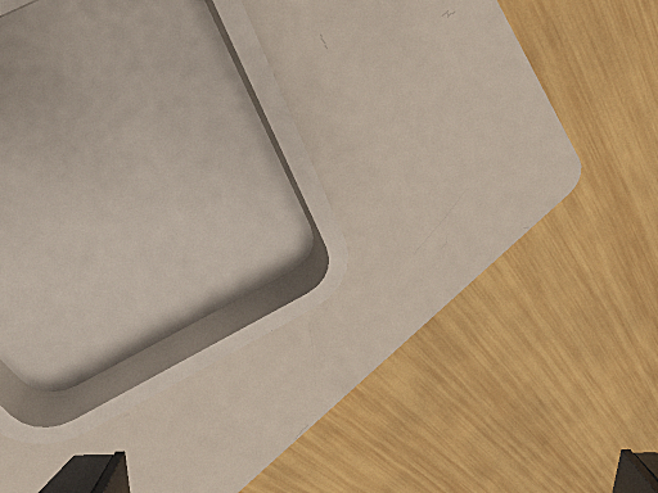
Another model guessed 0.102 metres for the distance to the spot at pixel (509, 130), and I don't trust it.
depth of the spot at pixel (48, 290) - 0.169 metres.
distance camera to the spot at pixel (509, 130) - 0.203 metres.
